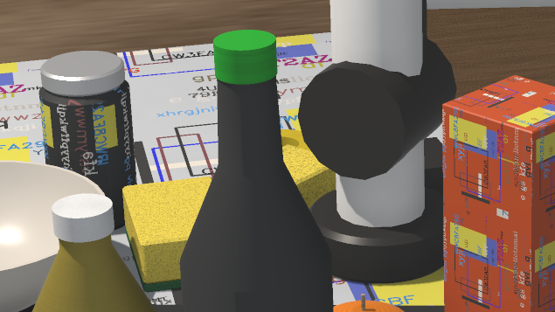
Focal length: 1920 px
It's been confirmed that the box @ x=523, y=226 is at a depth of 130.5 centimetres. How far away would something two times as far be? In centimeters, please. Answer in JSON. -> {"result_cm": 261}
